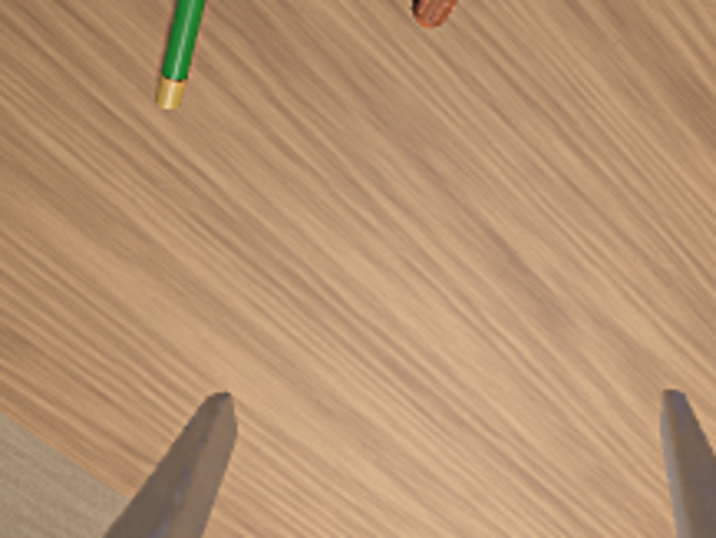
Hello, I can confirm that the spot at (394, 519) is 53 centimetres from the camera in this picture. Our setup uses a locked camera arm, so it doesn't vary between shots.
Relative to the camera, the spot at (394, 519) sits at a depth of 53 centimetres.
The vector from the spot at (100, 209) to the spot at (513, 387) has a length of 20 centimetres.
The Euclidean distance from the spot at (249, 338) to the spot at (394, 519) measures 13 centimetres.
